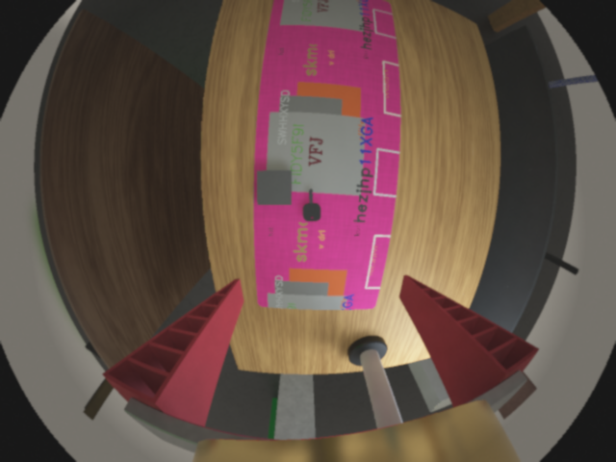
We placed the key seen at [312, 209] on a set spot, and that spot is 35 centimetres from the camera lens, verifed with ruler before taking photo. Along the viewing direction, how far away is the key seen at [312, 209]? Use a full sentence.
In camera coordinates, the key seen at [312, 209] has a depth of 35 centimetres.

